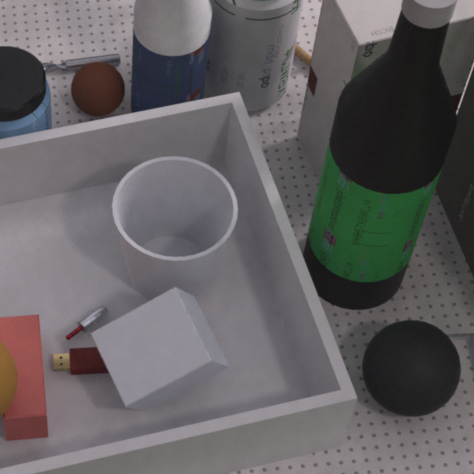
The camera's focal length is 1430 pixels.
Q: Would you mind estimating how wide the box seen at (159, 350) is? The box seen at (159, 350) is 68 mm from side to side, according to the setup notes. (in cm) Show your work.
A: Actual span ≈ 6.8 cm (given)
No estimate is needed, so the answer is 6.8 cm.
